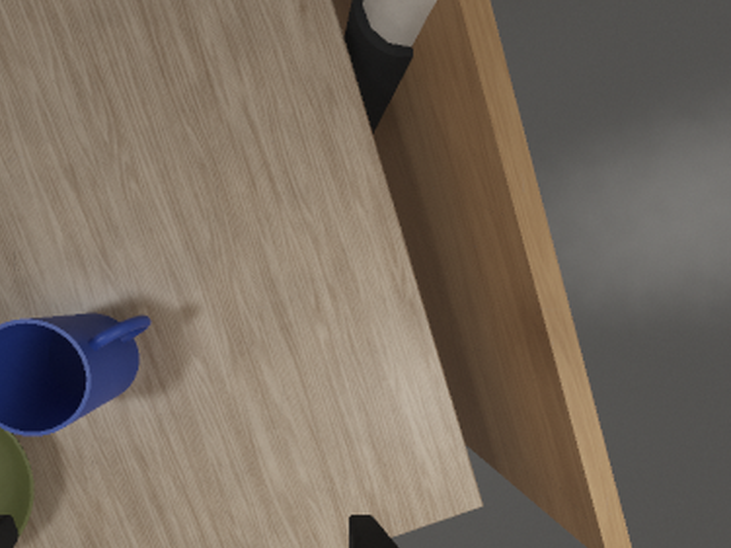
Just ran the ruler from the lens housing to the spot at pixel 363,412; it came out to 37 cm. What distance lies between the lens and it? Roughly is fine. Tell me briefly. The answer is 37 cm.
